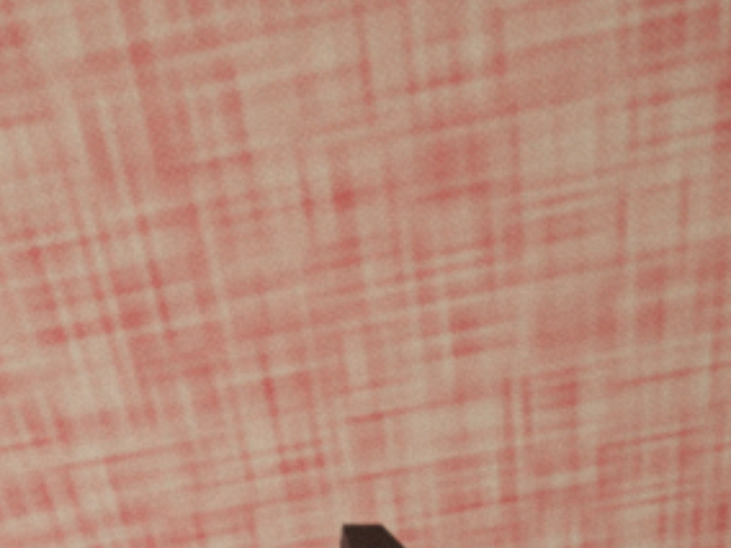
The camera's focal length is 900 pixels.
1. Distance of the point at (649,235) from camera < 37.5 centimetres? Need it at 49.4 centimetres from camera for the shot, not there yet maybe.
Yes.
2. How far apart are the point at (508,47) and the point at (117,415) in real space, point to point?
Looks like 12.7 centimetres.
